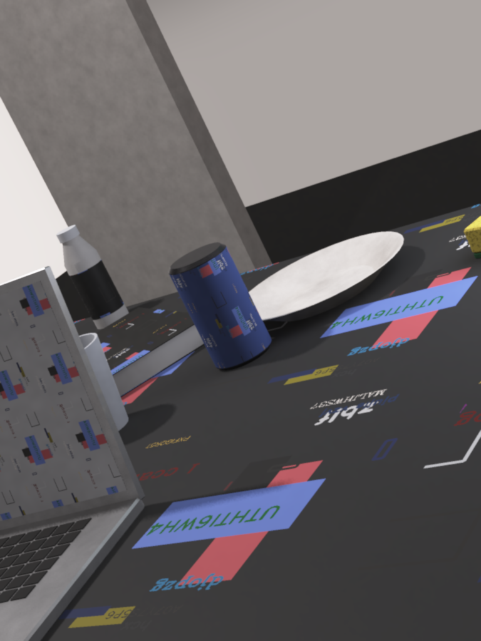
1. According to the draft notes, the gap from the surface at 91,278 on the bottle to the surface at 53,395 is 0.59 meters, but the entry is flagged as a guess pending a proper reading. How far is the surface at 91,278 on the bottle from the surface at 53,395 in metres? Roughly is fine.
0.66 meters
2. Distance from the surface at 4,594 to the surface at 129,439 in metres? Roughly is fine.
0.28 meters
